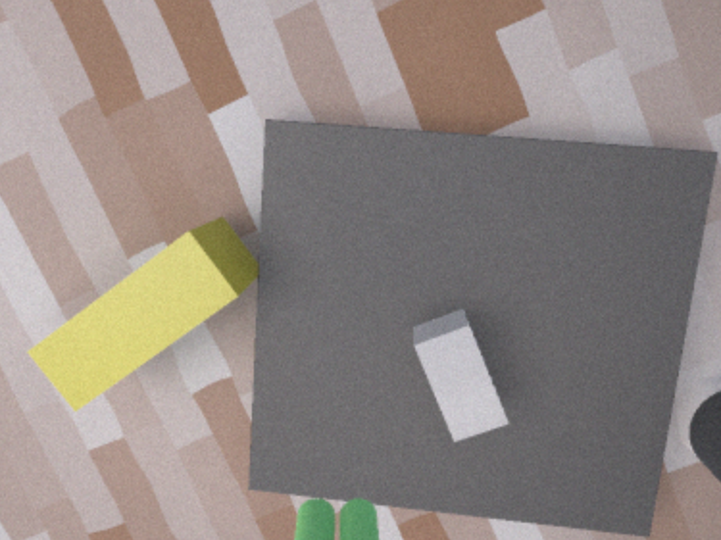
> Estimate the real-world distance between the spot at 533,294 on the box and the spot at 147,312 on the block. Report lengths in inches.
7.5 inches
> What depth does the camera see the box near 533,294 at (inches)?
11.6 inches
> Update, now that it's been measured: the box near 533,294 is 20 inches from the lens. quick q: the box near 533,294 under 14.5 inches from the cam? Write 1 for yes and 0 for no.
0
